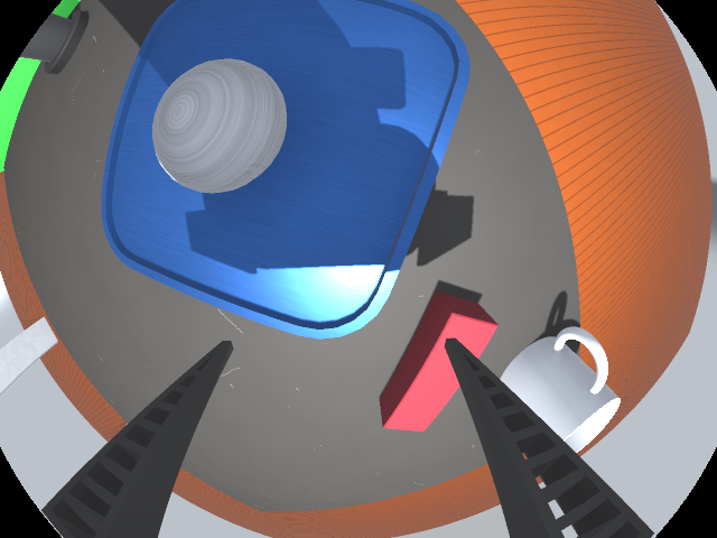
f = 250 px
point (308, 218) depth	14 cm
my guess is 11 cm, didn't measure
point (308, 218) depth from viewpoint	14 cm
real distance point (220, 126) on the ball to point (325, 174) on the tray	7 cm
